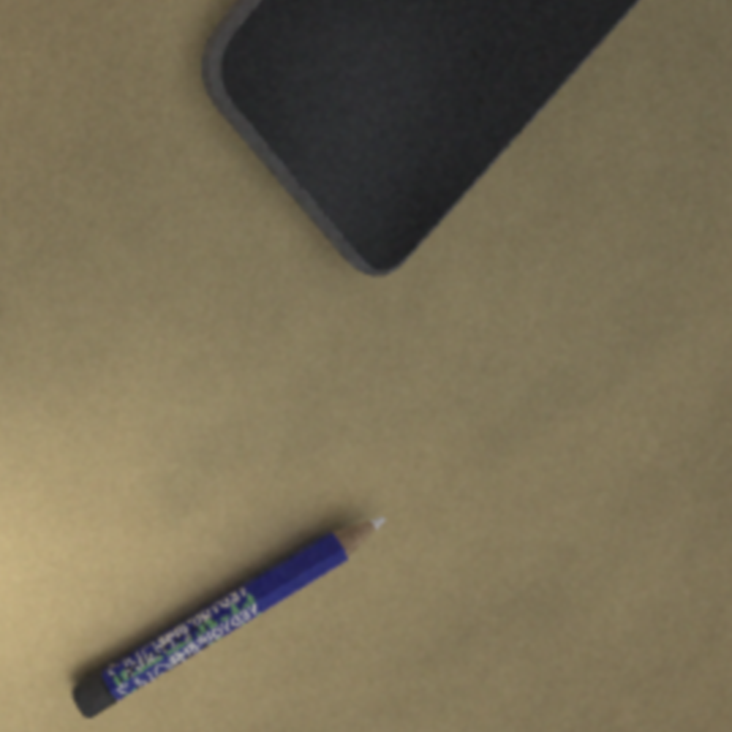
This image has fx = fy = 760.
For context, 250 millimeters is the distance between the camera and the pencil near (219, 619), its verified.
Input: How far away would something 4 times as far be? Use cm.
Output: 100 cm
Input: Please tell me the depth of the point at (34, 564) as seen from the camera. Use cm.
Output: 21.8 cm
